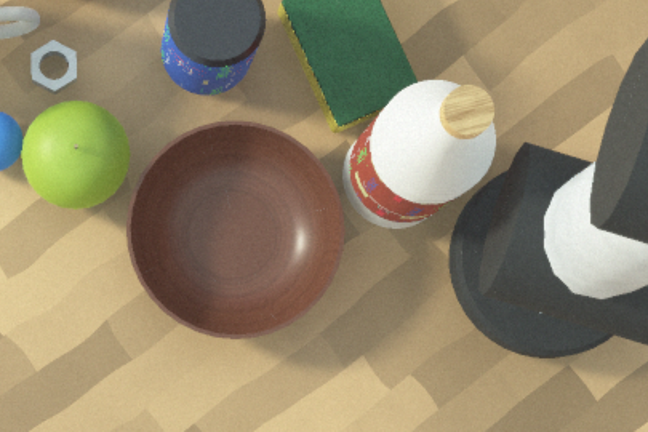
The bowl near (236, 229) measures 0.15 m across.
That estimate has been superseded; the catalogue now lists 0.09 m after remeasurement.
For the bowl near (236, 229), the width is 0.09 m.
